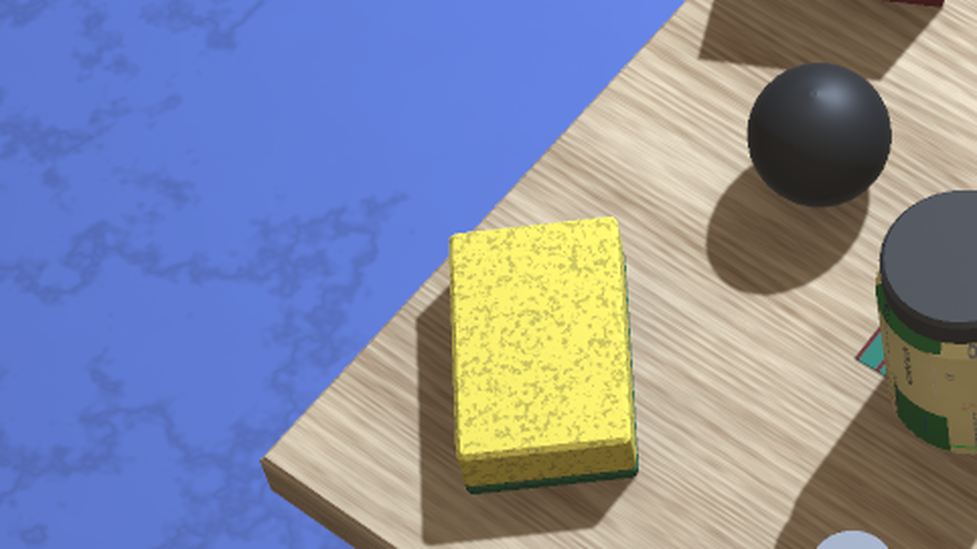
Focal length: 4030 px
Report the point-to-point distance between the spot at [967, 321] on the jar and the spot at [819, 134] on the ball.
0.14 m
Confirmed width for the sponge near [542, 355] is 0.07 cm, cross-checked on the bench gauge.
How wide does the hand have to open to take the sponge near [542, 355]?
0.07 cm can't be right. It looks like about 0.07 m.
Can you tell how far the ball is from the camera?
1.65 m
